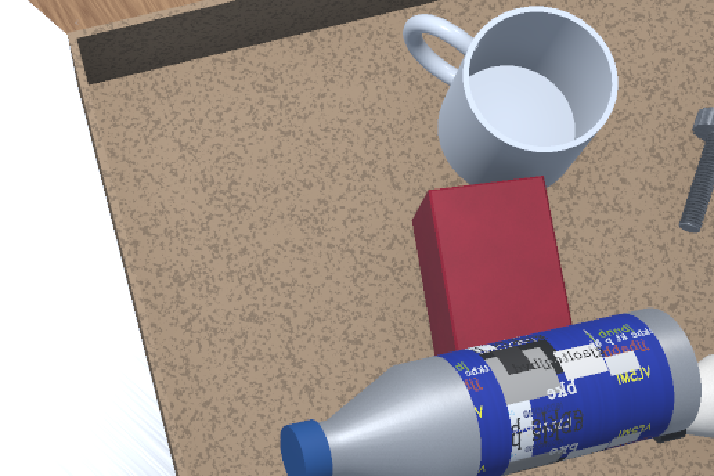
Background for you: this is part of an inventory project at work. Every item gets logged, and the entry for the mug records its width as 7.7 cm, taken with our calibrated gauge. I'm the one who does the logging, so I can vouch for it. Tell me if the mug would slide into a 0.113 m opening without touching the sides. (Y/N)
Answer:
Y
